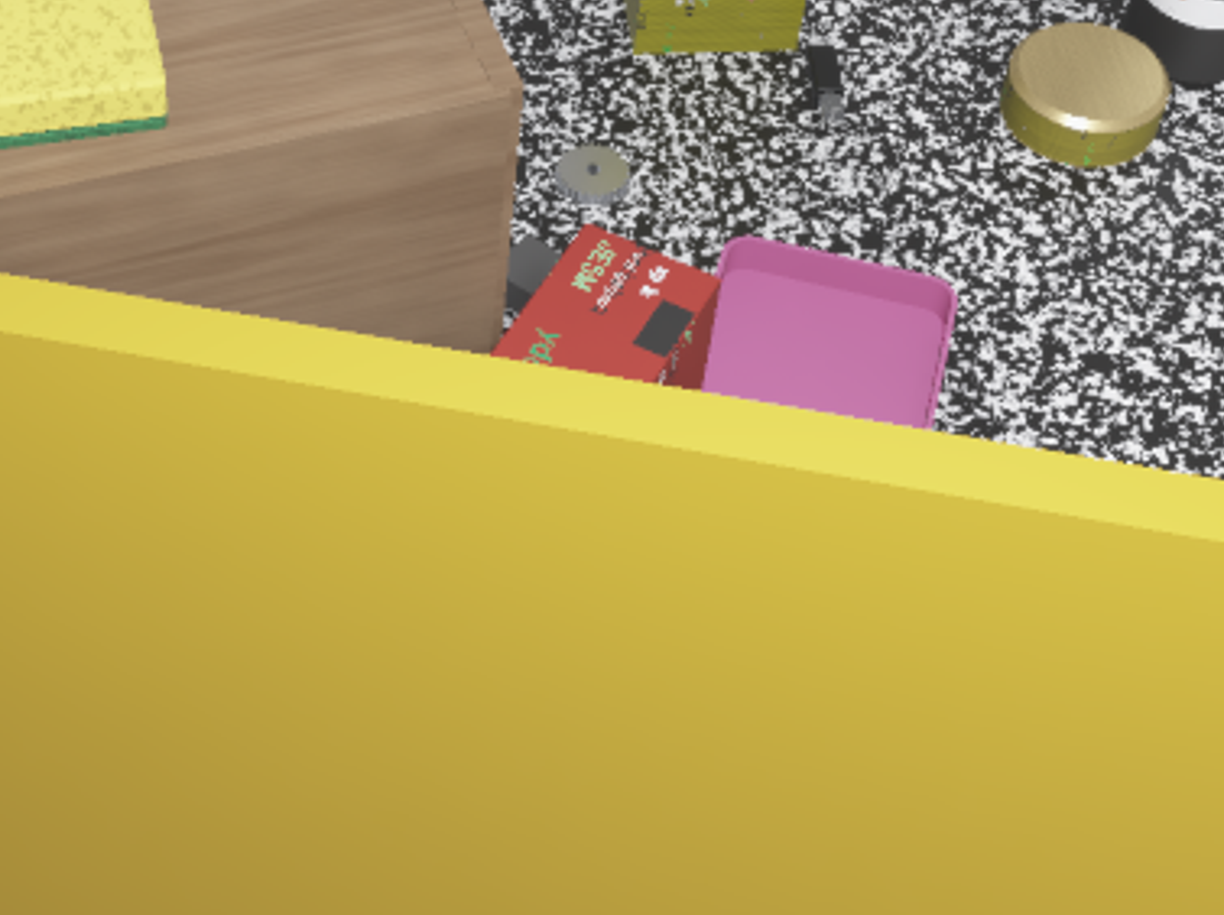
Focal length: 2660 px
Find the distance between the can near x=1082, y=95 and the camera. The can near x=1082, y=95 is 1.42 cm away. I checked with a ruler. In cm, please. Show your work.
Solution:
1.42 cm can't be right, so I'll go by the picture.
True span ≈ 8.2 cm
Edges: (1007, 69), (1158, 119)
Span in the image = √((1158 − 1007)² + (119 − 69)²) = 159 px
Distance = focal length × true span ÷ span in the image = 2660 × 8.2 ÷ 159 = 137.2 cm
